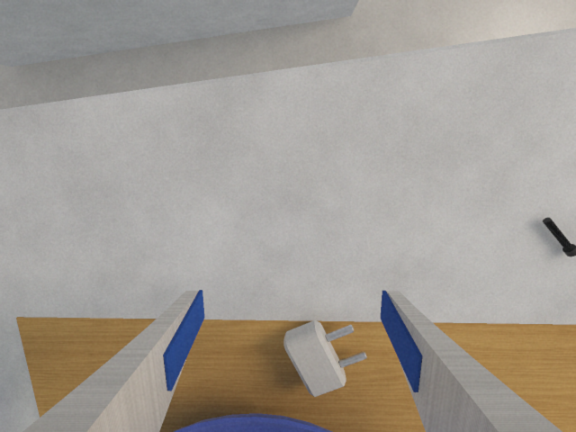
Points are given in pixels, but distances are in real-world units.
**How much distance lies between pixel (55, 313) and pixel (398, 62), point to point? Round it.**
~9 in.

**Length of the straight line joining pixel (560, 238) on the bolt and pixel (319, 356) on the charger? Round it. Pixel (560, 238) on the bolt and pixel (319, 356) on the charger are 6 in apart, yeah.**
6 in.

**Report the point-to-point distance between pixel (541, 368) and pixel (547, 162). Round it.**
~5 in.

